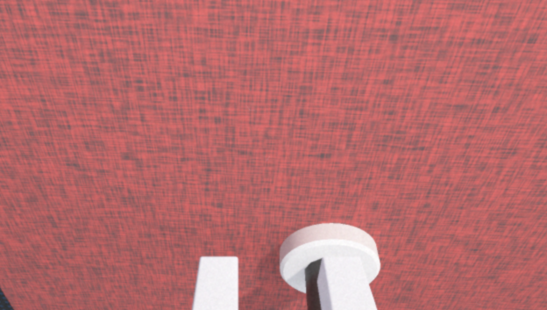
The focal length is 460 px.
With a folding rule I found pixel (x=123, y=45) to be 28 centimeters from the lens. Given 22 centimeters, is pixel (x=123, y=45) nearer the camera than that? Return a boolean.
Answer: False
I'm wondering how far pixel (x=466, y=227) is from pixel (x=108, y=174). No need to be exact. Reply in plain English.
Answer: A straight line from pixel (x=108, y=174) to pixel (x=466, y=227) would be 30 centimeters long.
